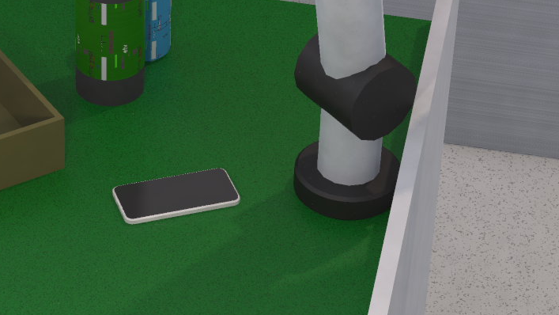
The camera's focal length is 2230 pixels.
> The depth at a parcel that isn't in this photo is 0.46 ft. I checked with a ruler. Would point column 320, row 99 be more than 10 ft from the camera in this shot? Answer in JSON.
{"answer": false}
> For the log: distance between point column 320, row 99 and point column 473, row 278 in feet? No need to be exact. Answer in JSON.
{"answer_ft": 4}
